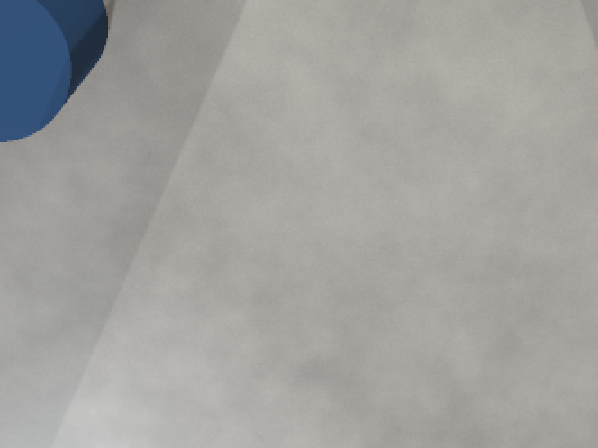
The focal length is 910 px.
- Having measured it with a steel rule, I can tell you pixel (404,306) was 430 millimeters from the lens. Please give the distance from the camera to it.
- 430 millimeters
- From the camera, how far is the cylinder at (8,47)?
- 297 millimeters
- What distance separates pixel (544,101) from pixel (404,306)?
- 112 millimeters
